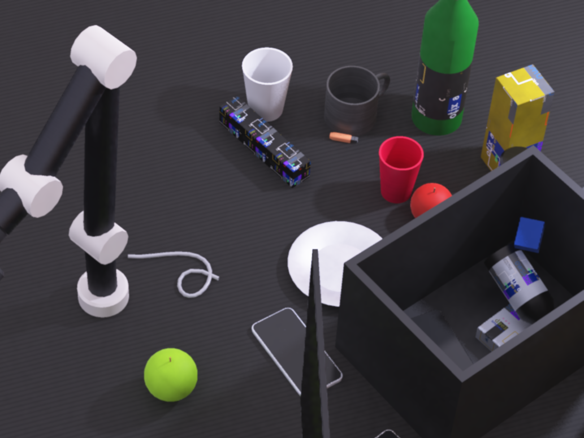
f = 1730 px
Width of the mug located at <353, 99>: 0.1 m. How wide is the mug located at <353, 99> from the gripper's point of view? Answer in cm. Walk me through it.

True size ≈ 10.0 cm, as given
Answer: 10.0 cm
